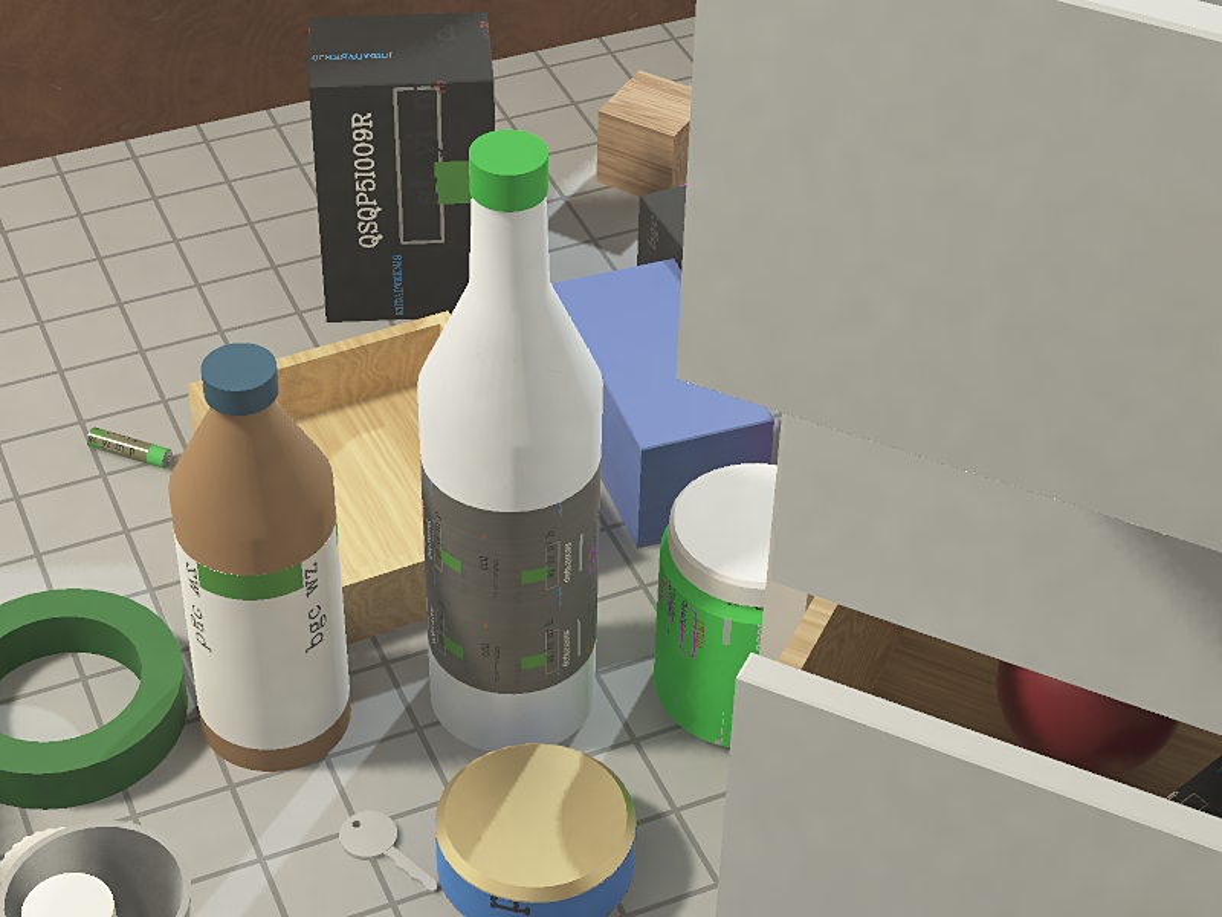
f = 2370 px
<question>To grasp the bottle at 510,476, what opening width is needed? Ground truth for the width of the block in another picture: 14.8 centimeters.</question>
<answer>7.4 centimeters</answer>
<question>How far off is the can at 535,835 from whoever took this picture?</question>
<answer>99.1 centimeters</answer>
